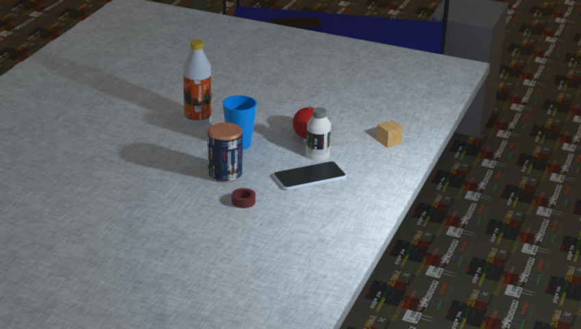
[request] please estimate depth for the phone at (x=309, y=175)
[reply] 2.45 m
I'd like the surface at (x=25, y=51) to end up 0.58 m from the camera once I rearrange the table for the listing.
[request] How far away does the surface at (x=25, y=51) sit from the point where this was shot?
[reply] 4.54 m
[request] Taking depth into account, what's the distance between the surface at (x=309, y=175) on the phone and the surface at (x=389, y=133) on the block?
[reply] 0.24 m
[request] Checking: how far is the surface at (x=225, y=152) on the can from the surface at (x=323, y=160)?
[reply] 0.25 m
